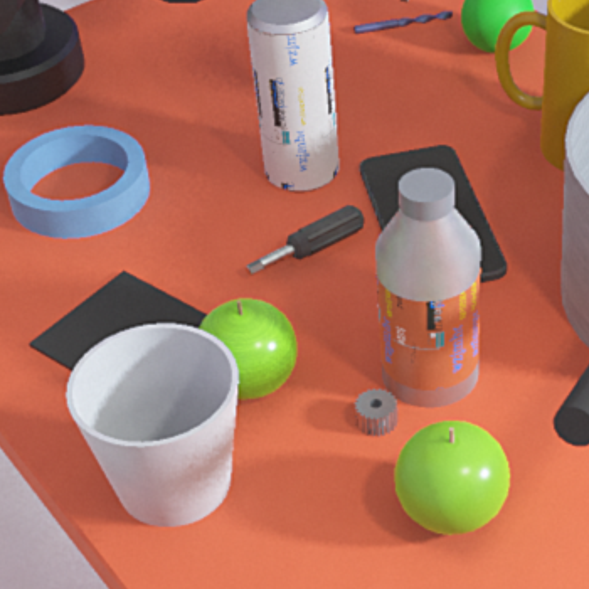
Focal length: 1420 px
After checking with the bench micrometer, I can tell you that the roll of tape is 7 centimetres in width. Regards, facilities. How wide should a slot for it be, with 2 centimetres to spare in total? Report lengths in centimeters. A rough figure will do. 9 centimetres
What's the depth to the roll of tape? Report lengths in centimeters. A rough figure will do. 70 centimetres
